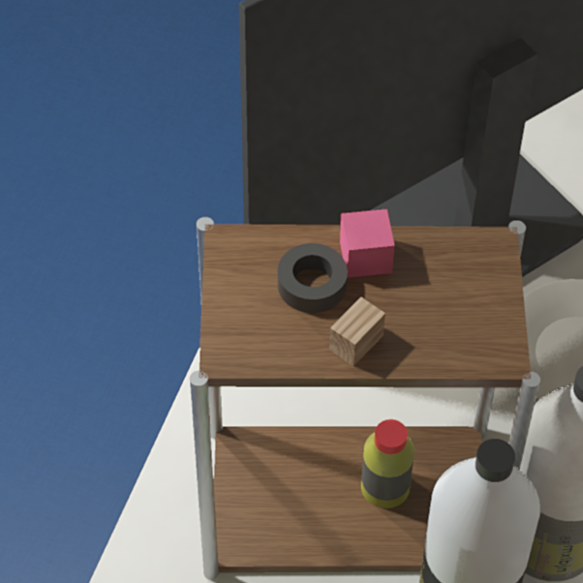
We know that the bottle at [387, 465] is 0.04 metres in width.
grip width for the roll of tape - 0.05 metres
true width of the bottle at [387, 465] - 0.04 metres
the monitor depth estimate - 1.44 metres
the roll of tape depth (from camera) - 1.22 metres
